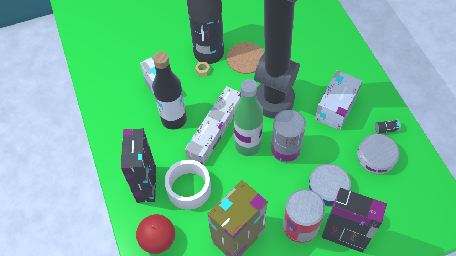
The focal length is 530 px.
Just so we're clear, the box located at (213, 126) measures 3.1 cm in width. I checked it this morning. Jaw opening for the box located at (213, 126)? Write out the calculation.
Physical span ≈ 3.1 cm (as stated)
Answer: 3.1 cm
